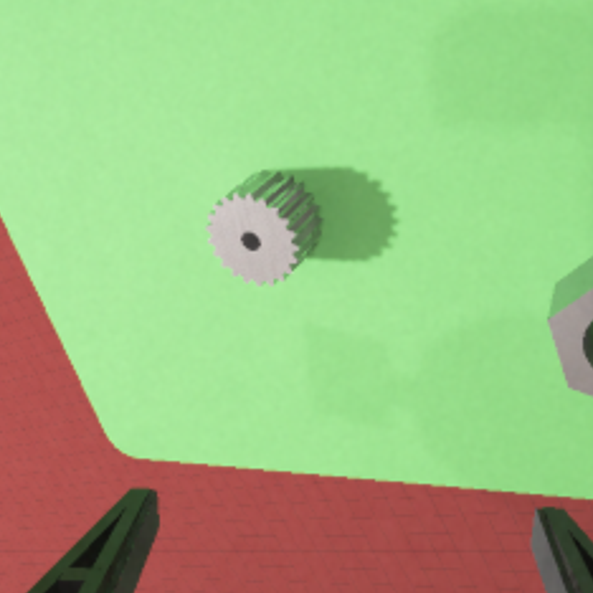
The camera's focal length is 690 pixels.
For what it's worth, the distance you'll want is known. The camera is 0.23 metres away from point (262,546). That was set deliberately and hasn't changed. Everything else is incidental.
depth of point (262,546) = 0.23 metres
